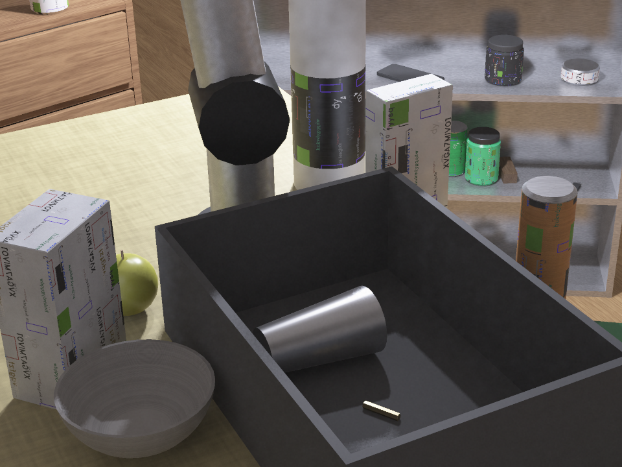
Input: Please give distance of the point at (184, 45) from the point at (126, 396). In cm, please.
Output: I get 342.7 centimetres.
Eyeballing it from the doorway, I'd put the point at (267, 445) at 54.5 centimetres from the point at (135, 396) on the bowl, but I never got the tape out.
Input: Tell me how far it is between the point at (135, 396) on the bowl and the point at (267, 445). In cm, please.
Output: 16.2 centimetres
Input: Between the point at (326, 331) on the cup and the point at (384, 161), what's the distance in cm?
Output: 25.1 centimetres or so.
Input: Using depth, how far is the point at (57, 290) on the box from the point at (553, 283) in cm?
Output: Just about 48.2 centimetres.
